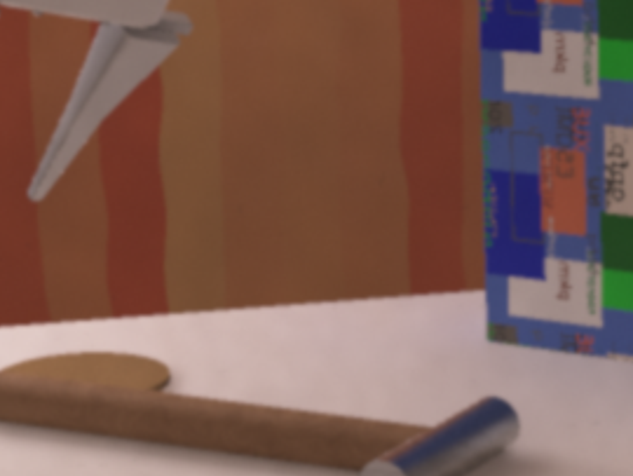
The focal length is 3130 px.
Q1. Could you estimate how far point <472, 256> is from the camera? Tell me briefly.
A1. The camera depth at point <472, 256> is 6.9 ft.

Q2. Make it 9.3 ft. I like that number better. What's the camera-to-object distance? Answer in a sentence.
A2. Relative to the camera, point <472, 256> sits at a depth of 6.9 ft.

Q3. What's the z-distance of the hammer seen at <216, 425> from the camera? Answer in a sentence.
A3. In camera coordinates, the hammer seen at <216, 425> has a depth of 4.9 ft.

